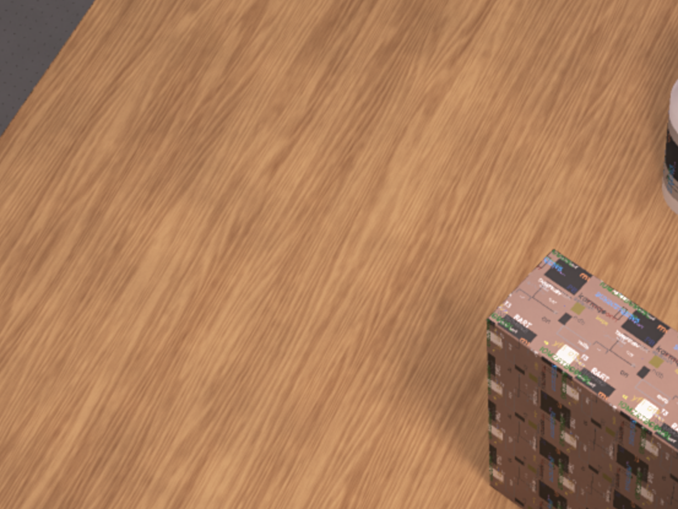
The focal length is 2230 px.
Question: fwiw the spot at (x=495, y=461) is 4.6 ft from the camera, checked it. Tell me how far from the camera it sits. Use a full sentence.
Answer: The distance from the camera to the spot at (x=495, y=461) is 4.6 ft.

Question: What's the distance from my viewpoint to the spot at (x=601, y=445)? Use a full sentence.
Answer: The depth of the spot at (x=601, y=445) is 4.2 ft.

